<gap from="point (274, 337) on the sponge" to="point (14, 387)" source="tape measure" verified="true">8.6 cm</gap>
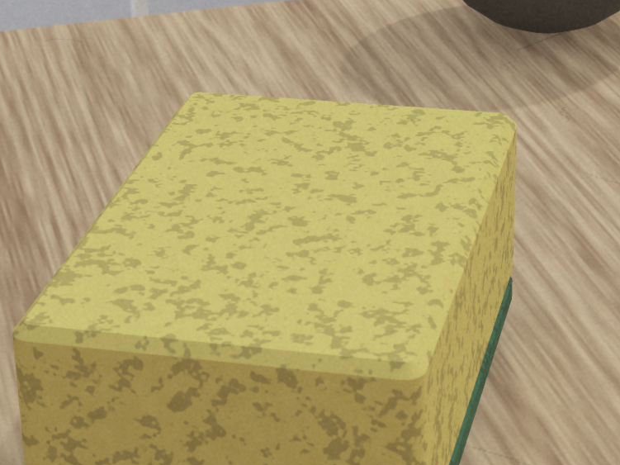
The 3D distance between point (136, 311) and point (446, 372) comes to 5.1 cm.
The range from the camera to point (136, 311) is 33.1 cm.
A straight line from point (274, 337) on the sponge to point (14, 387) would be 8.6 cm long.
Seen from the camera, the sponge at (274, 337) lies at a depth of 32.3 cm.
